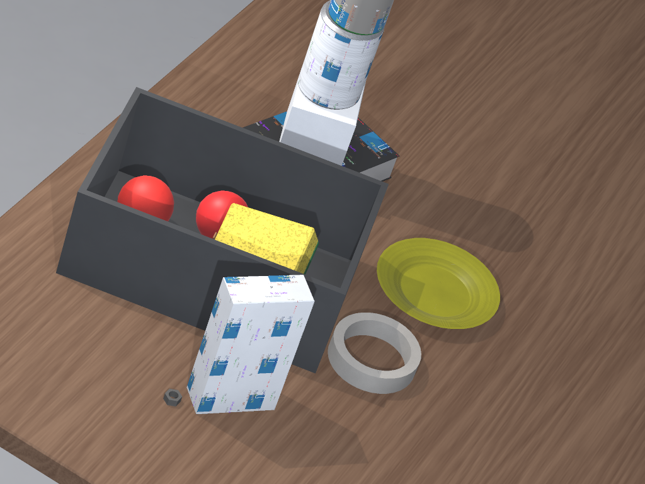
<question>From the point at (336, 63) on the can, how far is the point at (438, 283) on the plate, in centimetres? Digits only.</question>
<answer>28</answer>
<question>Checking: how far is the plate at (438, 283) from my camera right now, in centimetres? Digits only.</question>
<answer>274</answer>
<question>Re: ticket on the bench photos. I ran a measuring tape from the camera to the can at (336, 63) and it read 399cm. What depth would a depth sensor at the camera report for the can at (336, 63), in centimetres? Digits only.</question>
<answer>399</answer>
